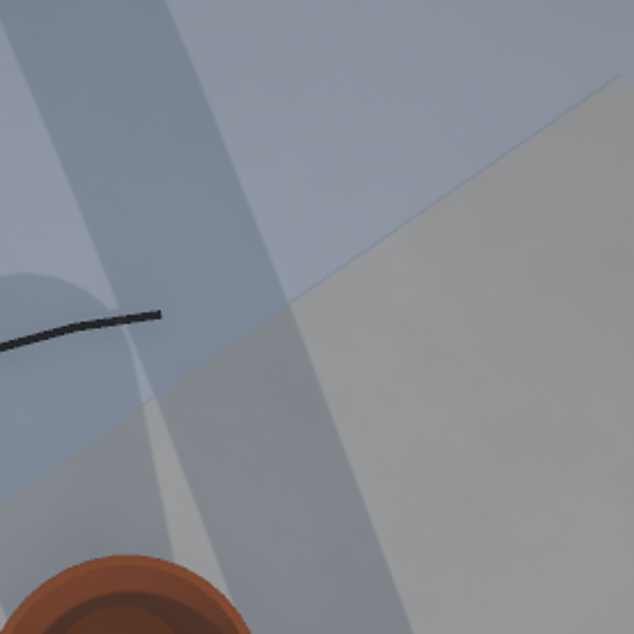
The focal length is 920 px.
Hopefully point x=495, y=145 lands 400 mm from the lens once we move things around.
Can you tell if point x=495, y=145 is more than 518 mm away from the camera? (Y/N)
N.
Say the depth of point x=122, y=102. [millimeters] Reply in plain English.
Its depth is about 406 mm.
